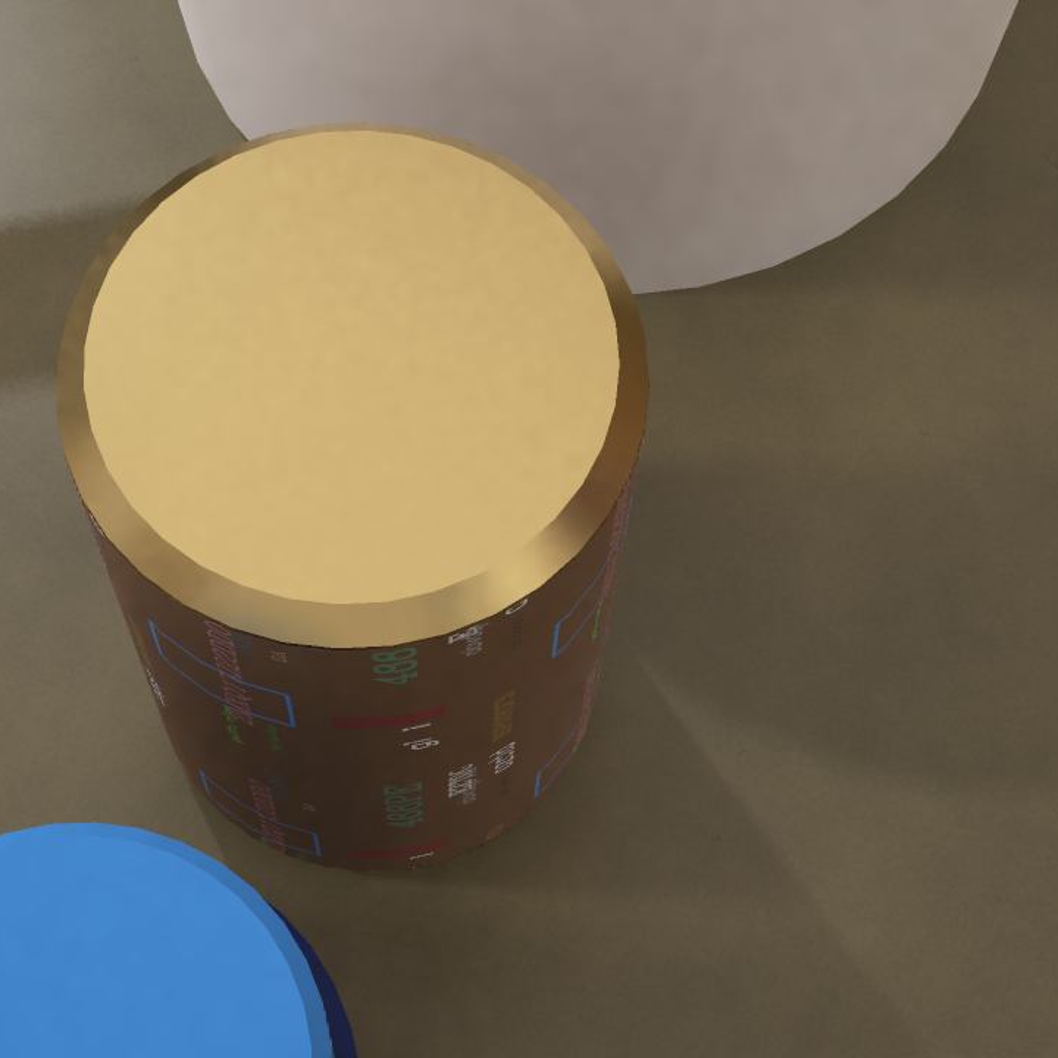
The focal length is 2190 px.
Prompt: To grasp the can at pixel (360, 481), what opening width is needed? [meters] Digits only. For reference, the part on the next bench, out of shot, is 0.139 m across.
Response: 0.071

